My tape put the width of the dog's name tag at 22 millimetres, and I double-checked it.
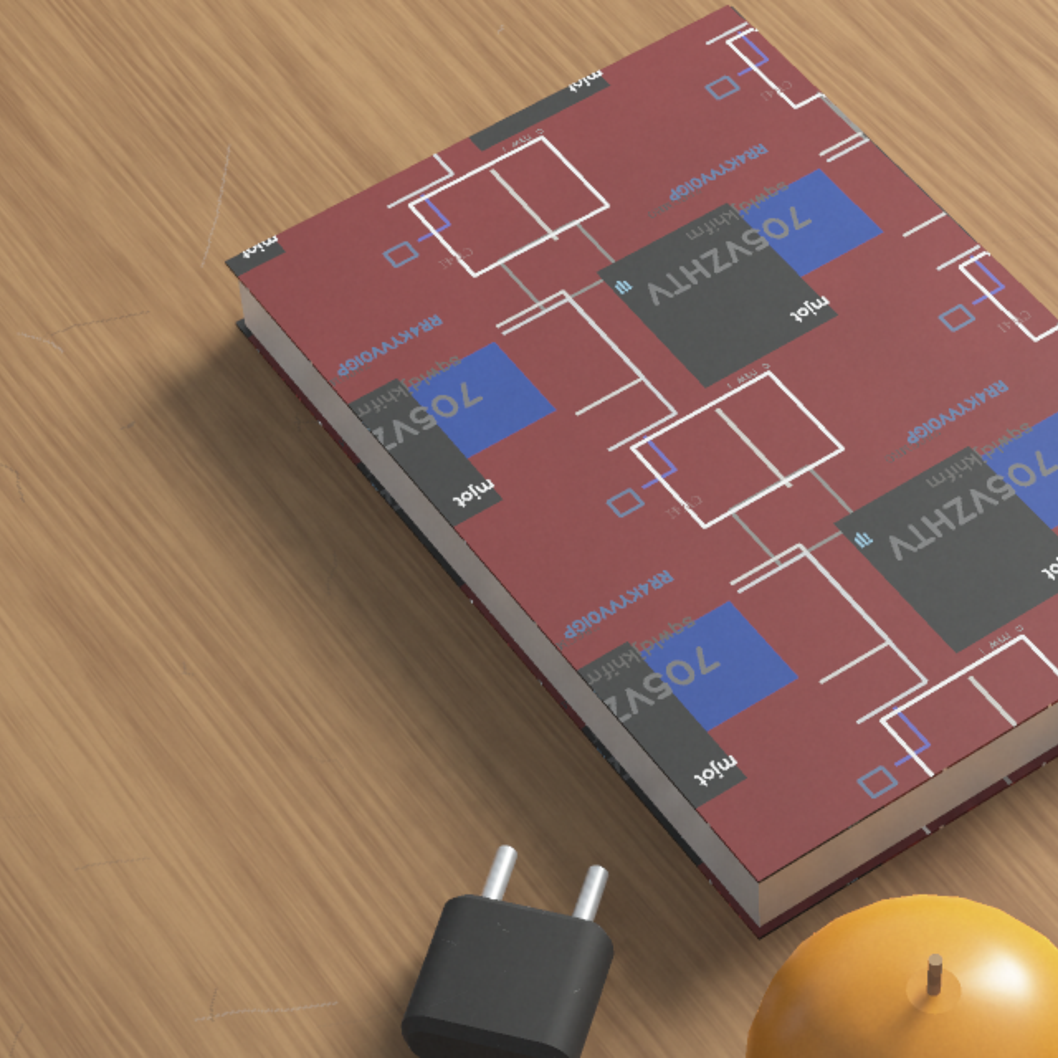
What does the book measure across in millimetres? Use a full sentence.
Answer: The span of the book from edge to edge is 141 millimetres.
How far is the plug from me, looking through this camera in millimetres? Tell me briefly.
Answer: The plug is at a depth of 730 millimetres.
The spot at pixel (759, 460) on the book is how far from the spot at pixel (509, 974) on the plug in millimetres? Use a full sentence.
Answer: Measured point to point, the spot at pixel (509, 974) on the plug and the spot at pixel (759, 460) on the book are 133 millimetres apart.
